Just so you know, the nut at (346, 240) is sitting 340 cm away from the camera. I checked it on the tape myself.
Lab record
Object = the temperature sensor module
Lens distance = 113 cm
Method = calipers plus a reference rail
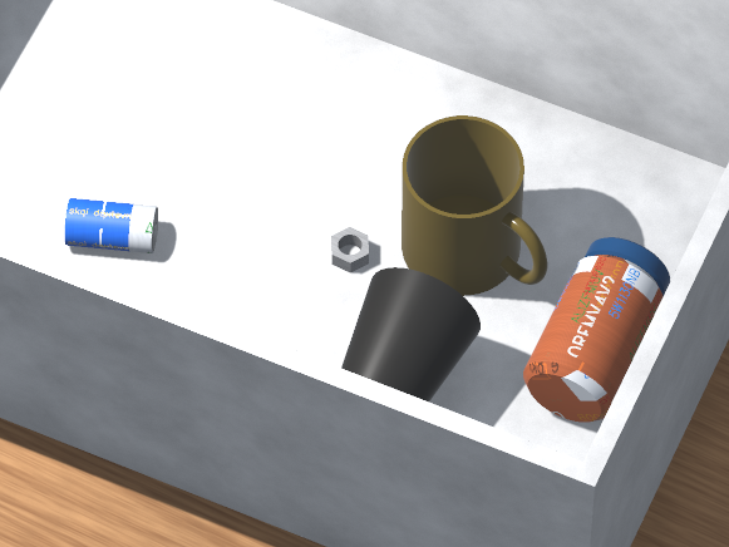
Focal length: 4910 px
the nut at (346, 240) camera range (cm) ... 340
